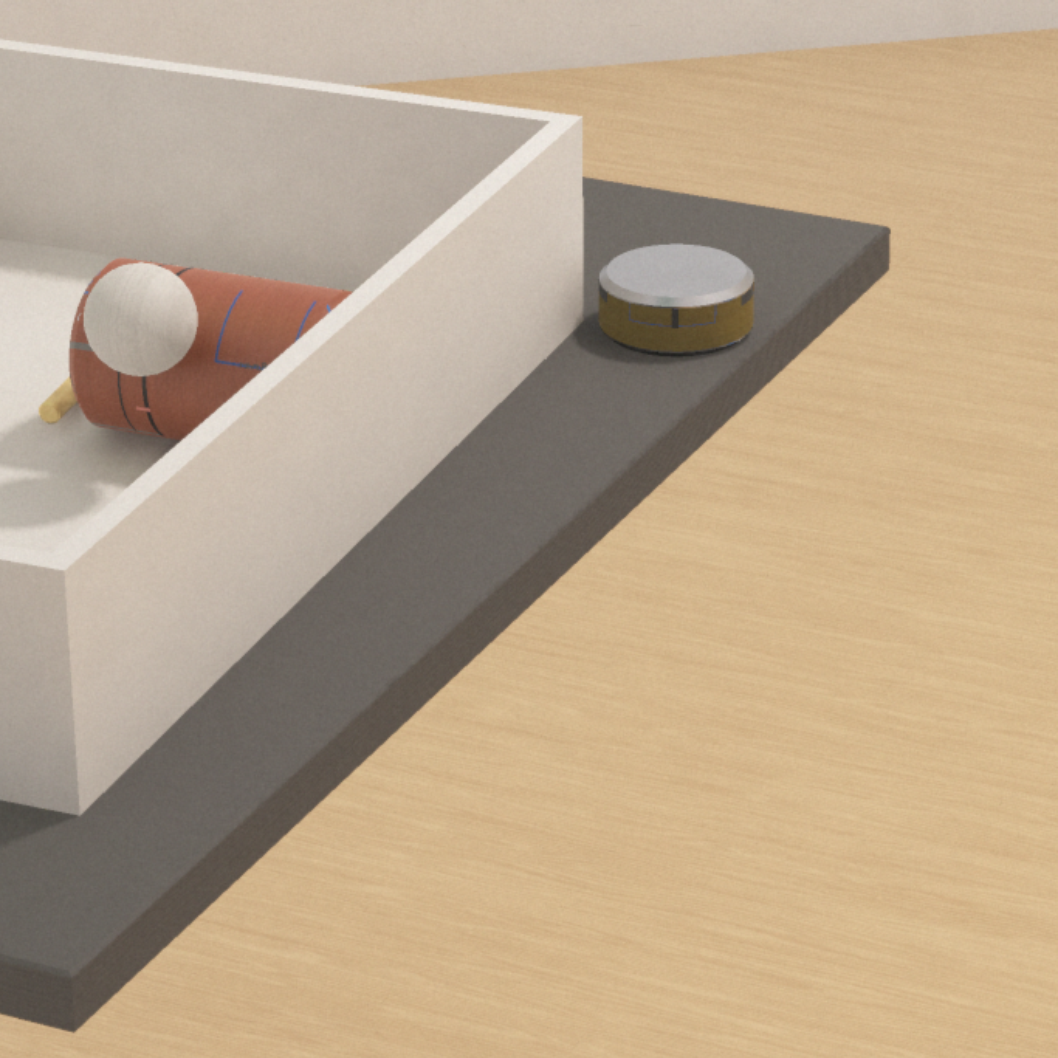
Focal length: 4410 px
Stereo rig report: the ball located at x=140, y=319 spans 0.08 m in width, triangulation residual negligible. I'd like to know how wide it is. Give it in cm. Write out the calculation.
True span ≈ 8.0 cm (from the question)
So the width is 8.0 cm.
